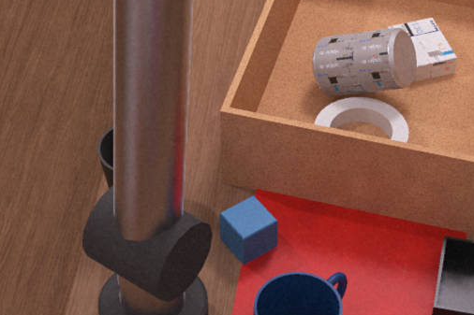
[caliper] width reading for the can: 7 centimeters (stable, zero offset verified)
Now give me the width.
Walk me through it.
Actual size ~ 7.0 cm (as stated)
Answer: 7.0 cm
